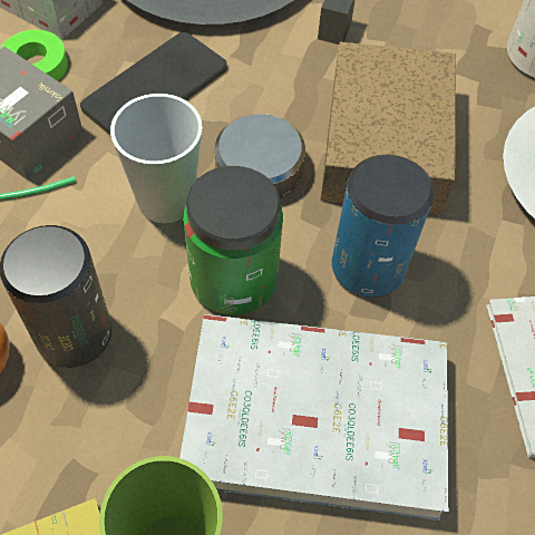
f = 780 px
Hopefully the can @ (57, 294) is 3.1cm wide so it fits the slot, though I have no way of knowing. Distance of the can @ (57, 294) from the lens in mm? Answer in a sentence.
The can @ (57, 294) is at a depth of 550 mm.
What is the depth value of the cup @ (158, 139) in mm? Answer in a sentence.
The distance from the camera to the cup @ (158, 139) is 708 mm.
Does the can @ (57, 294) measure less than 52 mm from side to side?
no
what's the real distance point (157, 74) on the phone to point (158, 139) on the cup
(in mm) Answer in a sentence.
The Euclidean distance from point (157, 74) on the phone to point (158, 139) on the cup measures 133 mm.
